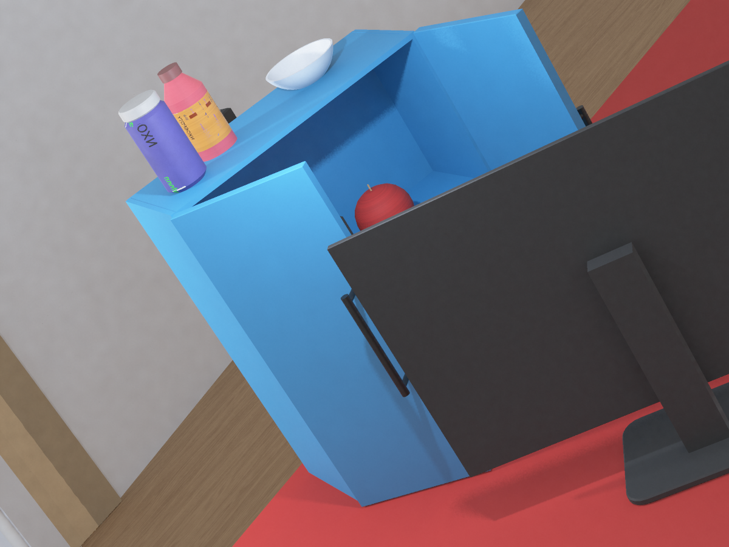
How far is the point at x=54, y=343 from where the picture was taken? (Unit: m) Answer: ~4.91 metres.
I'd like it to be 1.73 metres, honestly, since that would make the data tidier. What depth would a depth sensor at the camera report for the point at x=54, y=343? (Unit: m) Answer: ~4.91 metres.
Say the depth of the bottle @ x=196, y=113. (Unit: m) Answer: ~2.18 metres.
